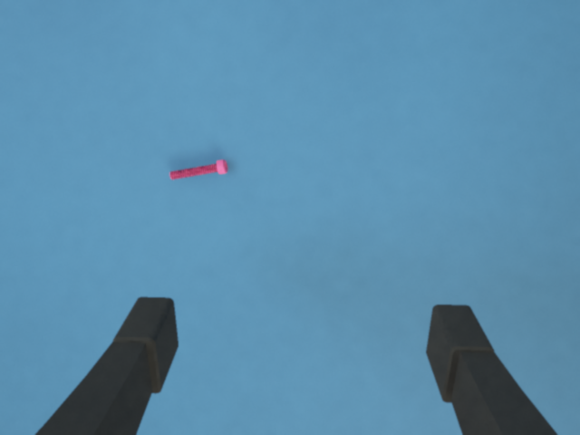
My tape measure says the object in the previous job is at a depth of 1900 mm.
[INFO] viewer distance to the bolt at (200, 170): 159 mm
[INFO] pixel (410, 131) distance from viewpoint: 151 mm
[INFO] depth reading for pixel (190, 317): 189 mm
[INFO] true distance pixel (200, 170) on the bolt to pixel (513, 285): 118 mm
